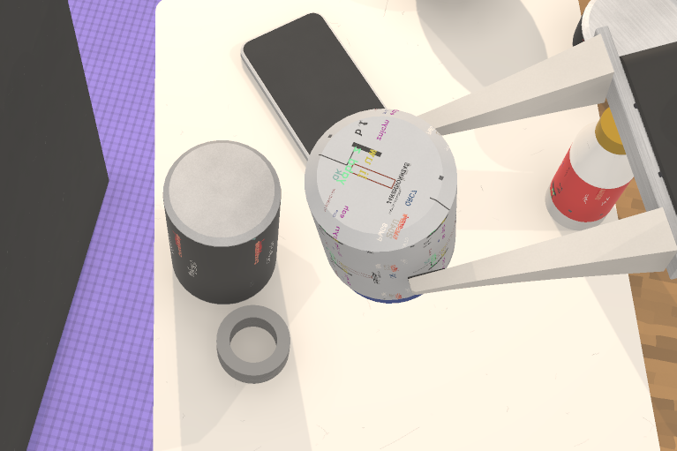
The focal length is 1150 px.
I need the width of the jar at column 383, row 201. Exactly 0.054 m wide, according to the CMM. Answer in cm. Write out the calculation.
Physical span = 5.4 cm (from the question)
So the width is 5.4 cm.
